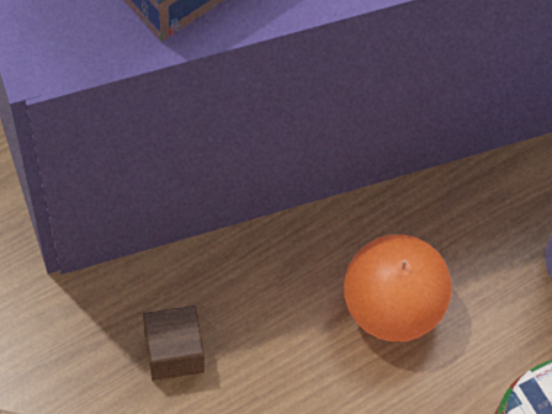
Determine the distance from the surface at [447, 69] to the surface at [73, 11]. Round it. 25 centimeters
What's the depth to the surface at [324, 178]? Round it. 110 centimeters
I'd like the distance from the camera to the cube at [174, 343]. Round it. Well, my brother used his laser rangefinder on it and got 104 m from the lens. Roughly 104 centimeters. The 104 m figure must have the wrong number or unit.
